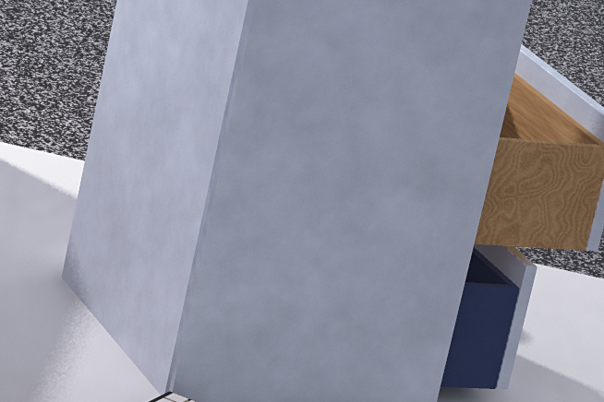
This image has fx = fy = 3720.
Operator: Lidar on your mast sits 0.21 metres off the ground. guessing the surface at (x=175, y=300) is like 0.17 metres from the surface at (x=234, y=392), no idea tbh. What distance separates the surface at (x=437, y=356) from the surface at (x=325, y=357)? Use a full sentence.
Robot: Measured in 3D, the distance from the surface at (x=437, y=356) to the surface at (x=325, y=357) is 0.11 metres.
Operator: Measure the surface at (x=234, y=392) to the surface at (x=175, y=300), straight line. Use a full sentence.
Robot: In the real scene, the surface at (x=234, y=392) and the surface at (x=175, y=300) are separated by 0.1 metres, point to point.
